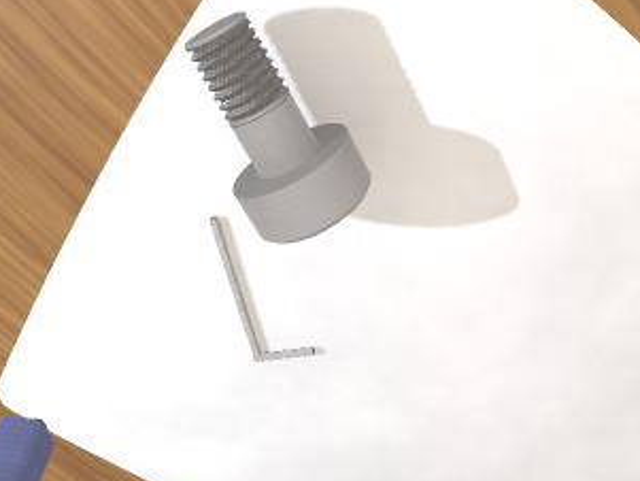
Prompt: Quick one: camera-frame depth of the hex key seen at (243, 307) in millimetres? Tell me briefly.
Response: About 263 mm from the camera.

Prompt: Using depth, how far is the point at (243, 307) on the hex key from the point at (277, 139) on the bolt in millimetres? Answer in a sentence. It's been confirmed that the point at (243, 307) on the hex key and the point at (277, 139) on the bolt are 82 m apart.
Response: That 82 m doesn't fit this picture. I'd estimate 82 mm.

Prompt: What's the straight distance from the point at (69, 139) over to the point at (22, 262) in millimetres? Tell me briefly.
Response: About 57 mm apart.

